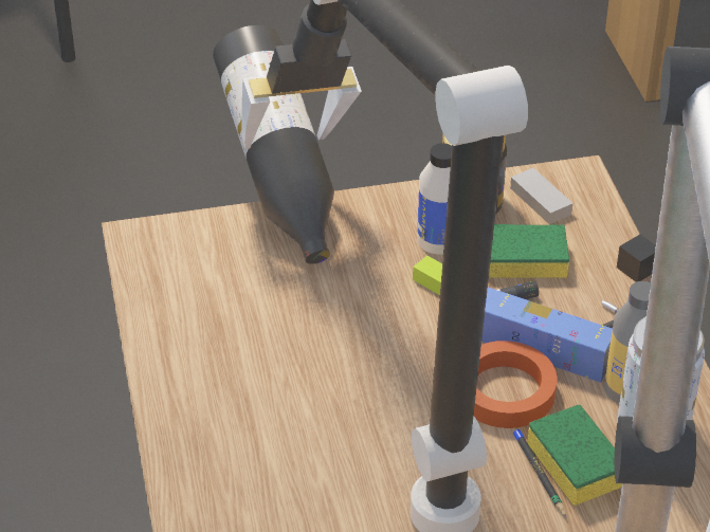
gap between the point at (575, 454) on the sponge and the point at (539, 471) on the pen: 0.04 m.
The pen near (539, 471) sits 1.65 m from the camera.
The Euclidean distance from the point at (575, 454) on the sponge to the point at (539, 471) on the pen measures 0.04 m.
